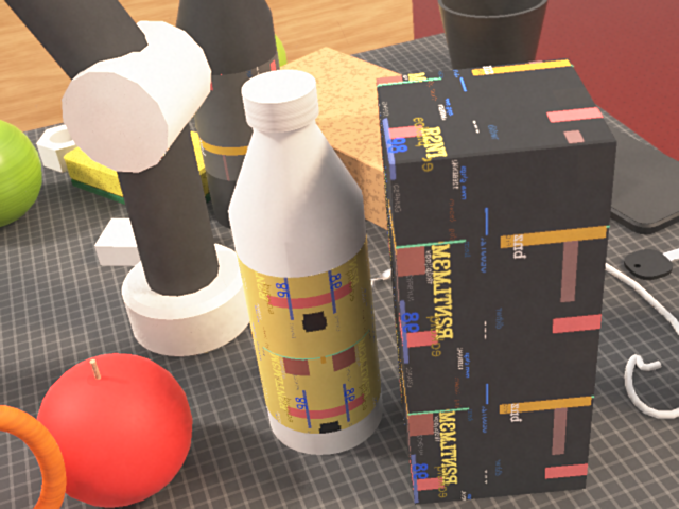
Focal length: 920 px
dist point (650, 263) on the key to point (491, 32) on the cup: 9.5 inches
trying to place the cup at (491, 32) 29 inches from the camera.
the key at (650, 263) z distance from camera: 21.6 inches
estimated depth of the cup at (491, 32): 27.5 inches
